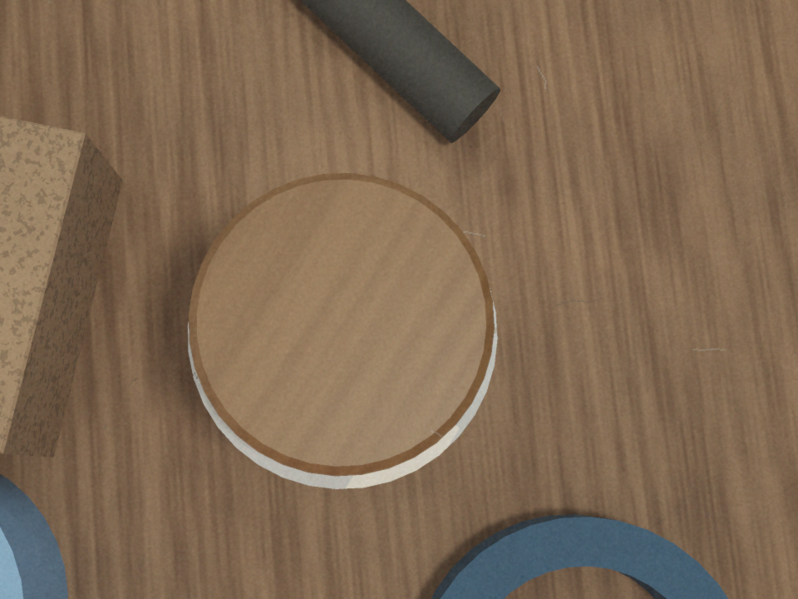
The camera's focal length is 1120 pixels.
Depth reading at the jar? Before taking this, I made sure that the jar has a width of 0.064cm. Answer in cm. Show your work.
0.064cm can't be right, so I'll go by the picture.
Physical span ≈ 6.5 cm
Opposite edges: (188, 331), (496, 331)
Span in the image = 496 - 188 = 308 px
Depth = focal length × physical span / span in the image = 1120 × 6.5 / 308 = 23.6 cm
